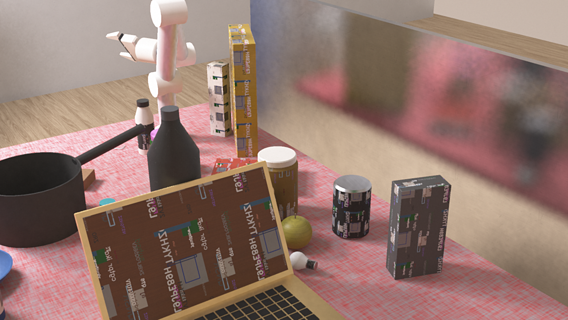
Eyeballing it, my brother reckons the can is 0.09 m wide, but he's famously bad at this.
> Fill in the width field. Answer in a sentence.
The physical width of the can comes out to 0.07 m.
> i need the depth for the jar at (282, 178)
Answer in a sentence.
The distance from the camera to the jar at (282, 178) is 1.3 m.
